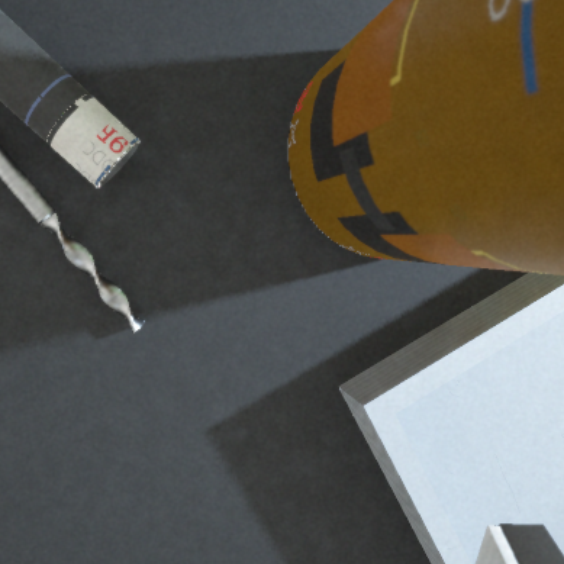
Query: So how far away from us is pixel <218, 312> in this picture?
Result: 14.2 centimeters.
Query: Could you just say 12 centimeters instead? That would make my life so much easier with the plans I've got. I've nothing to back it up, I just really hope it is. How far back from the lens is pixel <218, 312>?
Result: 14.2 centimeters.
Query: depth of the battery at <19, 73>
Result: 11.4 centimeters.
